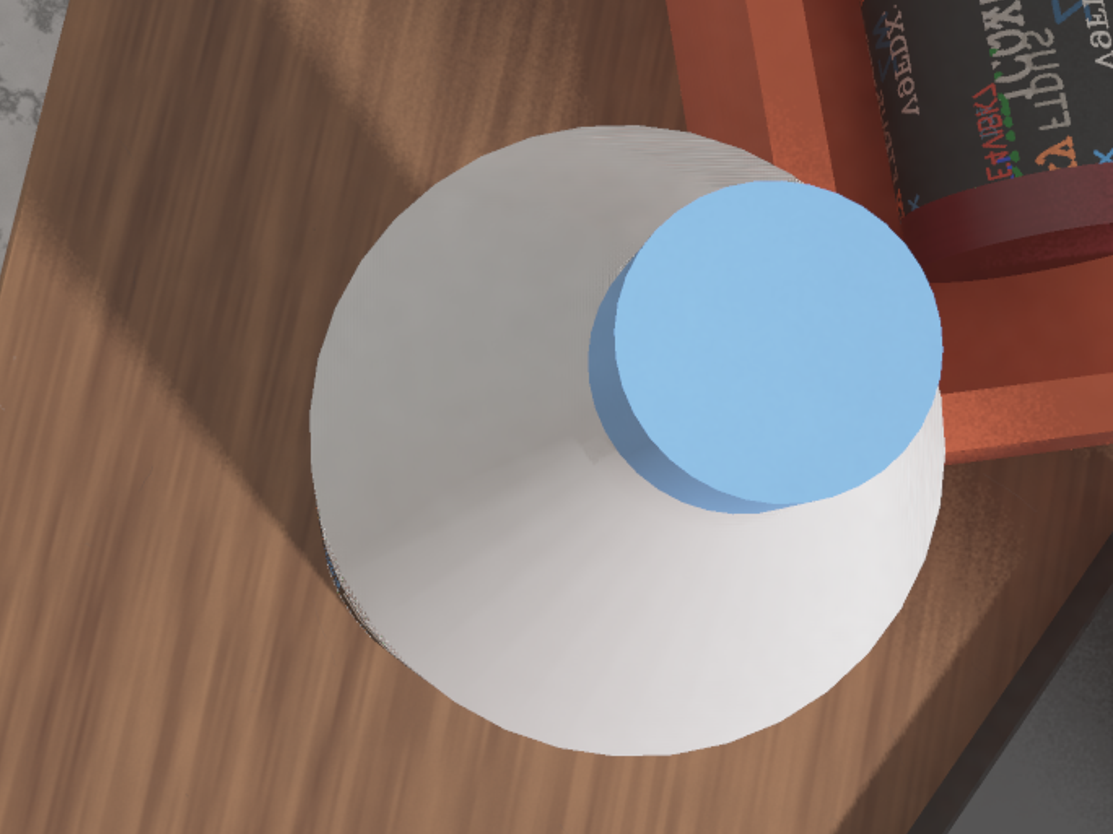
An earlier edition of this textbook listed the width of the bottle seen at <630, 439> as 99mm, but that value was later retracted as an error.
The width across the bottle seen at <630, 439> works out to 85mm.
